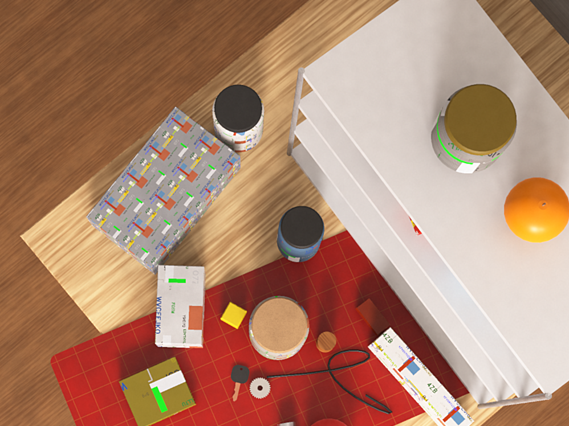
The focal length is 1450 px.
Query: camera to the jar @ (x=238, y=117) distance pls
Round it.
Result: roughly 214 cm
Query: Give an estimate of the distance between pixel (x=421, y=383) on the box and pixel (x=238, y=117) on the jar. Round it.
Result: roughly 48 cm
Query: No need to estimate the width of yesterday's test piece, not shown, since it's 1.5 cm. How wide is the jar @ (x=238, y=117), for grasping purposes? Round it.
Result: roughly 7 cm
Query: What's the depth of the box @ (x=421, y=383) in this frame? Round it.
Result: roughly 216 cm
